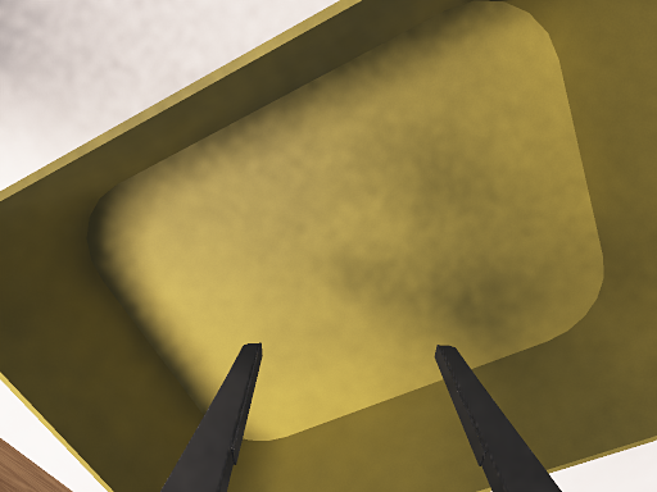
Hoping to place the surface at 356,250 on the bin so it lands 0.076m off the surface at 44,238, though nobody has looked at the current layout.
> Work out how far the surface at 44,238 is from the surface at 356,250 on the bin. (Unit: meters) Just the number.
0.16
